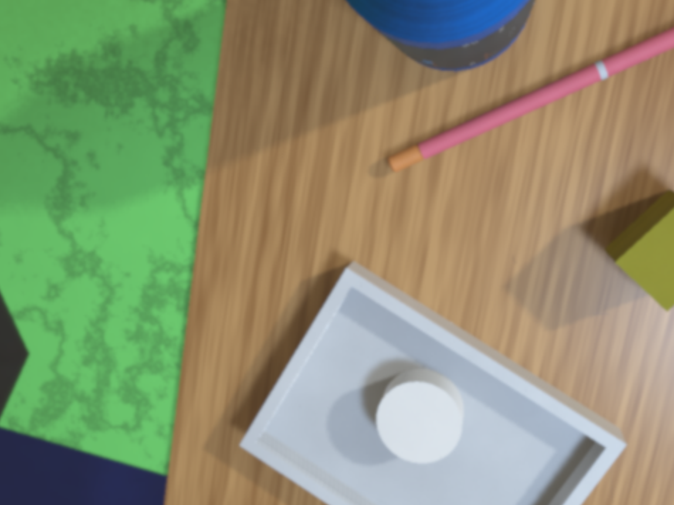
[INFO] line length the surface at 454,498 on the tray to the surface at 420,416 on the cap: 2 in
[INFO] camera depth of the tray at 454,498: 12.5 in
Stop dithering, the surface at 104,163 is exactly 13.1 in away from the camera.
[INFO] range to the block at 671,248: 10.1 in
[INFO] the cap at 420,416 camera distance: 11.7 in
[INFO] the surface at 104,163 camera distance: 13.1 in
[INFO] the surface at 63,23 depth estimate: 12.8 in
